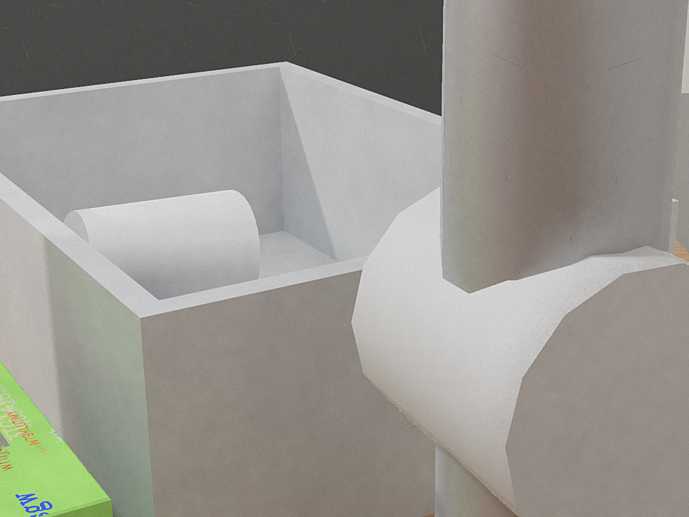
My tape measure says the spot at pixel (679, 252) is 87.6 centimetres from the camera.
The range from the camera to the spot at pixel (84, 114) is 82.1 centimetres.
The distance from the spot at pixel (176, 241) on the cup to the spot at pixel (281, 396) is 15.9 centimetres.
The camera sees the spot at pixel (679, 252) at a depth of 87.6 centimetres.
